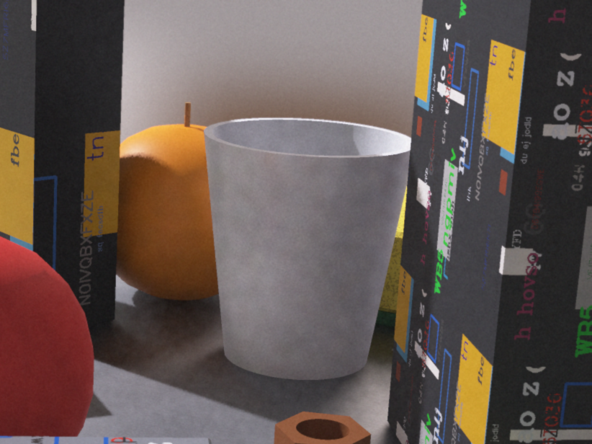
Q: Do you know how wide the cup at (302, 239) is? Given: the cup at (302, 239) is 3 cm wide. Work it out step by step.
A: Physical span = 3.0 cm (from the question)
No estimate is needed, so the answer is 3.0 cm.
